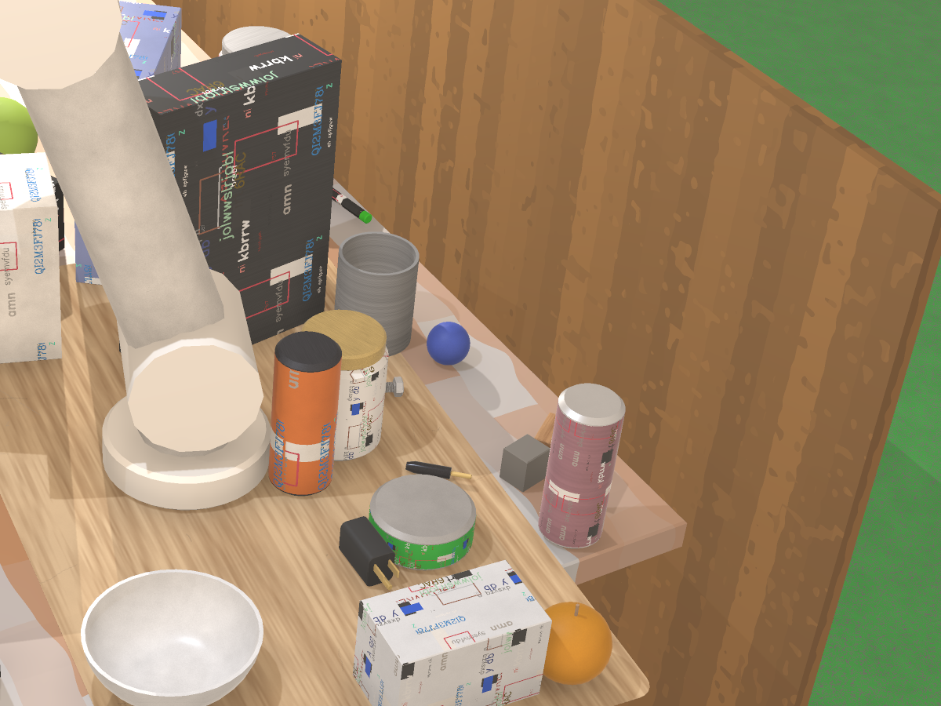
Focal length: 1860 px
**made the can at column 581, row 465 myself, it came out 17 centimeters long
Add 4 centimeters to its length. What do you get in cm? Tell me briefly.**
That would be 21 centimeters.

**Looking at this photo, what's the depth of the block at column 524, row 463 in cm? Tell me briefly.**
188 centimeters from the camera.

